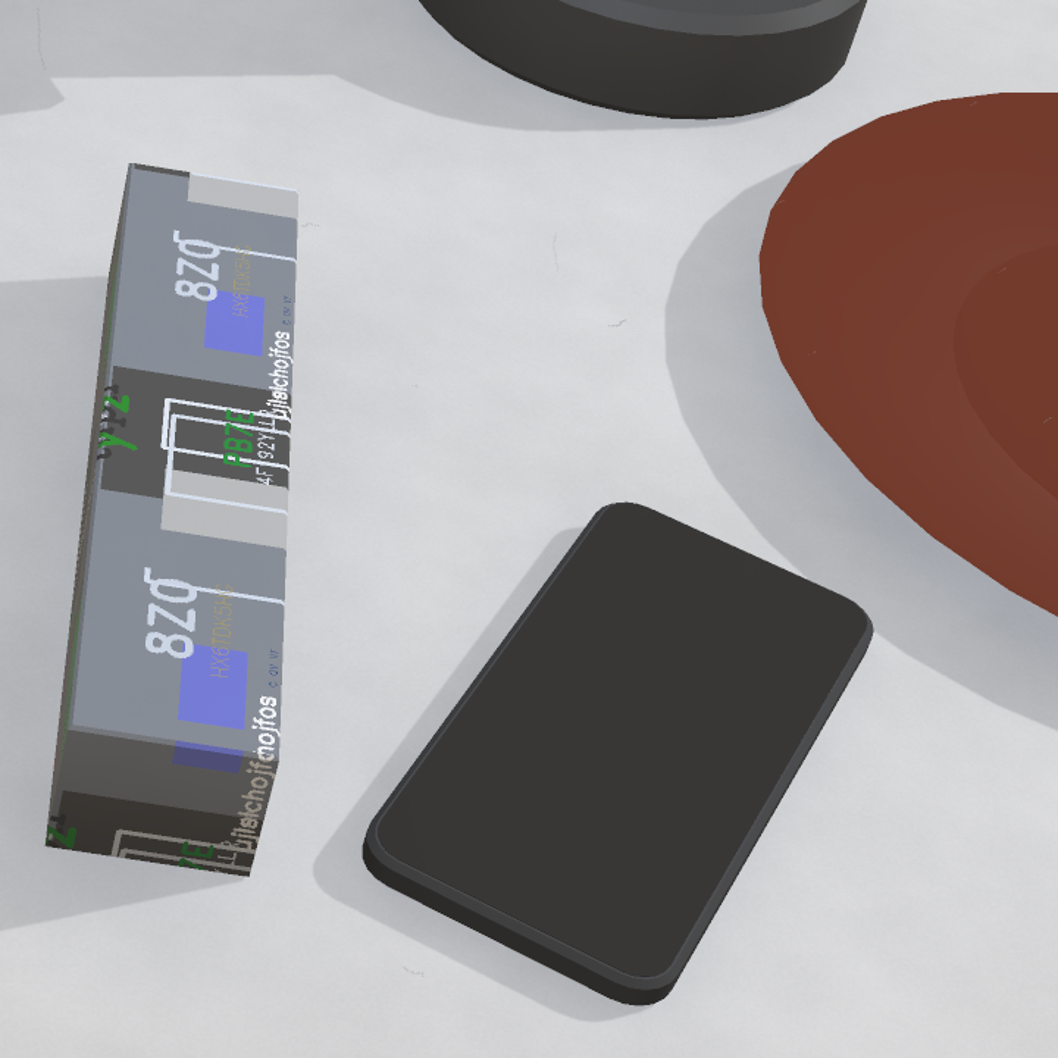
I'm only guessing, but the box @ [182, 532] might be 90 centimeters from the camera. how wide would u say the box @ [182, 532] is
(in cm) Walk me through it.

Distance ≈ 68.7 cm
Opposite edges: (82, 508), (285, 530)
Size in the image = √((285 - 82)² + (530 - 508)²) = 204 px
Focal length ≈ 3170 px
Physical size = distance × size in the image / focal length = 68.7 × 204 / 3170 = 4.4 cm
